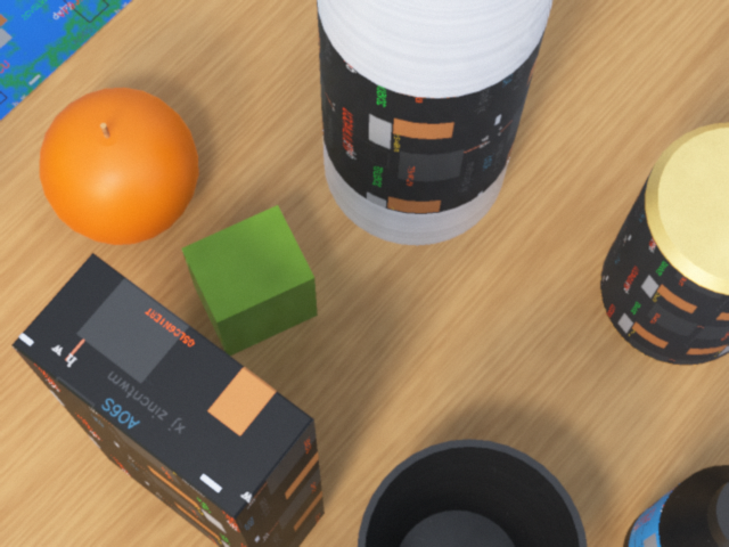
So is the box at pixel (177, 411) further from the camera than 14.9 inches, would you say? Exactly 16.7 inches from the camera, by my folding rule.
yes
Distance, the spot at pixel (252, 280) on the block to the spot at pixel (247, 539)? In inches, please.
It comes to 5.9 inches.
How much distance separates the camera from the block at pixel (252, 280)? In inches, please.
The camera is 22.8 inches from the block at pixel (252, 280).
